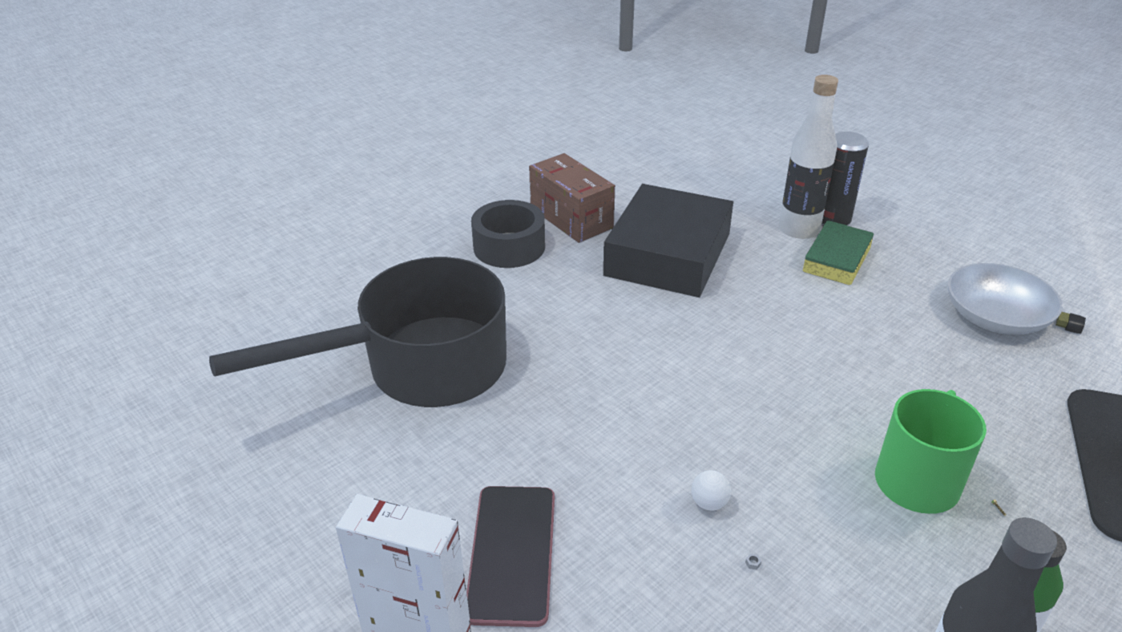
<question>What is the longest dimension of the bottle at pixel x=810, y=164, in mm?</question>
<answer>236</answer>
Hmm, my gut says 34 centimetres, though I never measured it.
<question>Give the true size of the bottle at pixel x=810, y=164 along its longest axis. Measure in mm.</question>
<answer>236</answer>
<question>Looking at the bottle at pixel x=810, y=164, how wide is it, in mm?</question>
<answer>58</answer>
